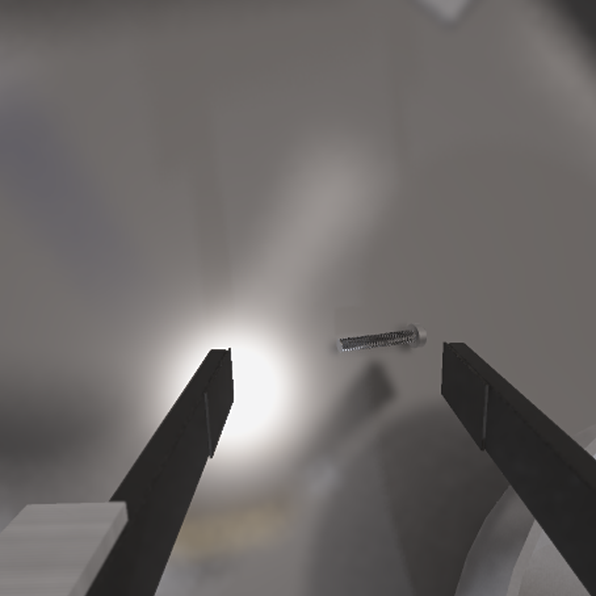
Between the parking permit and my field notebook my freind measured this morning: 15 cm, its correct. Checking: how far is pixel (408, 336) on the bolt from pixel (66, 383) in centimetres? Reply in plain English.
A straight line from pixel (408, 336) on the bolt to pixel (66, 383) would be 14 cm long.

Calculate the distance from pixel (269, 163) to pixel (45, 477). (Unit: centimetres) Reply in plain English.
The vector from pixel (269, 163) to pixel (45, 477) has a length of 15.7 cm.

